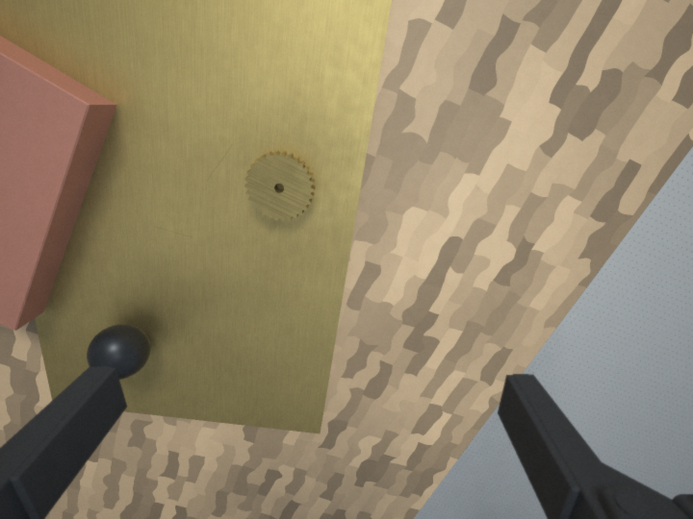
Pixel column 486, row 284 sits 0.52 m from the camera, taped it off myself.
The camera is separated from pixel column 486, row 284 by 0.52 m.
